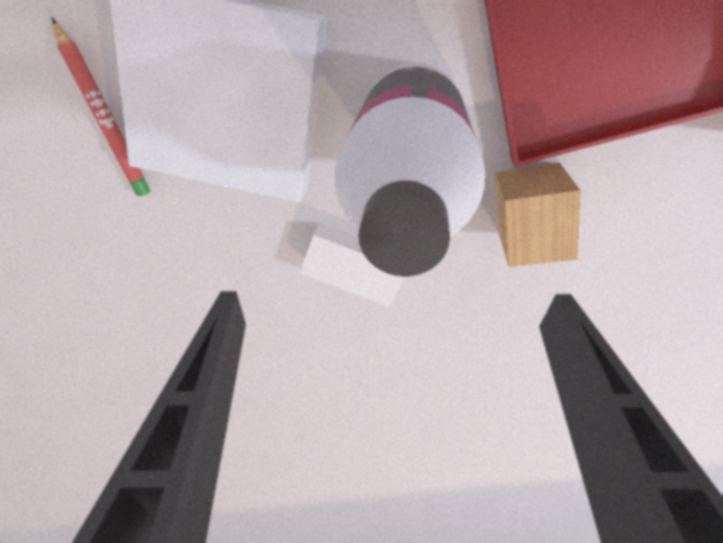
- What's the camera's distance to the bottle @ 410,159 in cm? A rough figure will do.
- 16 cm.
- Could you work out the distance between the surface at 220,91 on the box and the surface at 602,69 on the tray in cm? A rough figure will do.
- 21 cm.
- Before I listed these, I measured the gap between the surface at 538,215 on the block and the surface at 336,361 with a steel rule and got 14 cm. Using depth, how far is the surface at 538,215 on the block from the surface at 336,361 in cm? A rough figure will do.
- 14 cm.
